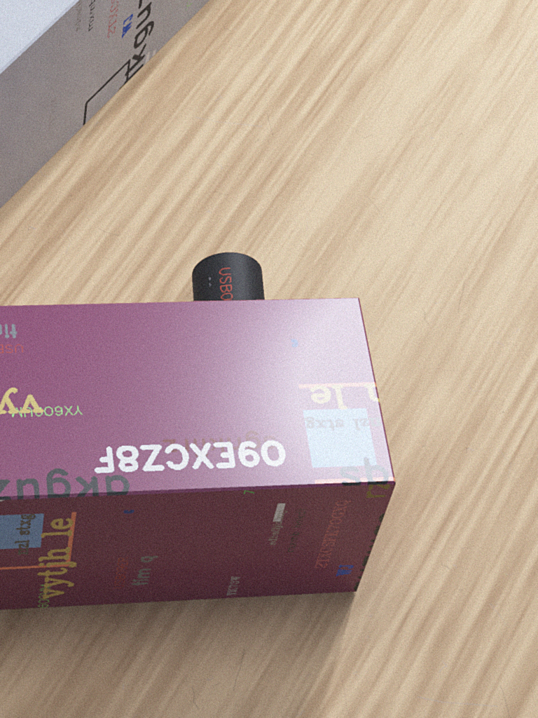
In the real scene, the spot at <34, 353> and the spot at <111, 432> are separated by 3.8 cm, point to point.
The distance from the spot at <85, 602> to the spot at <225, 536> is 5.8 cm.
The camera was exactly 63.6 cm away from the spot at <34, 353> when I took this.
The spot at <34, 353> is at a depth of 63.6 cm.
